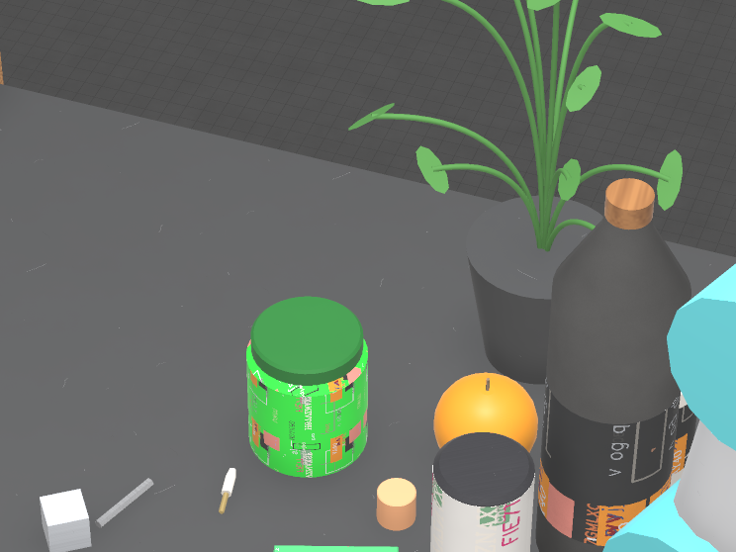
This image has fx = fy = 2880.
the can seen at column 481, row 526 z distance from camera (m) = 1.84
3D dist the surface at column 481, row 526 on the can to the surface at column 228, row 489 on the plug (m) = 0.23
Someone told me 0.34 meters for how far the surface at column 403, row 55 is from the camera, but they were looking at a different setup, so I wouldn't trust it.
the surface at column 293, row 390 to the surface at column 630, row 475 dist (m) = 0.24
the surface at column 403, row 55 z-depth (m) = 3.37
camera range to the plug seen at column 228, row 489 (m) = 1.99
